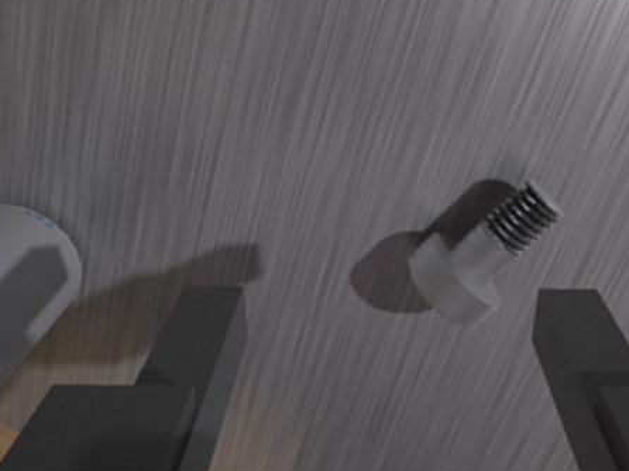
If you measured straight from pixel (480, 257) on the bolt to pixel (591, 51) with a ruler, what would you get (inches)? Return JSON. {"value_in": 3.4}
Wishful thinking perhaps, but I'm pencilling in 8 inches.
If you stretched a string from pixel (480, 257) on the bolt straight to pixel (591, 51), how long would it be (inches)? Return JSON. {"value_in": 3.4}
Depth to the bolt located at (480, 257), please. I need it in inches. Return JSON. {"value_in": 8.9}
